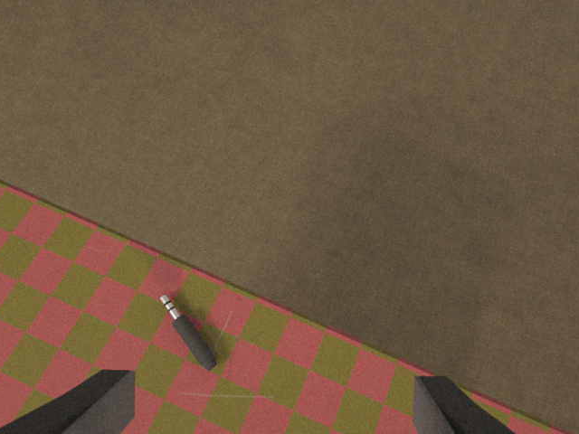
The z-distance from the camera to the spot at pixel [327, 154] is 1211 mm.
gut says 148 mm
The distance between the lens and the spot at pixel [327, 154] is 1211 mm.
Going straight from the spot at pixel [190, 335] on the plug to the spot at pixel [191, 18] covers 1491 mm.
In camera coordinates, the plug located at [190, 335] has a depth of 179 mm.
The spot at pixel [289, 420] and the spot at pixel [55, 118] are 1385 mm apart.
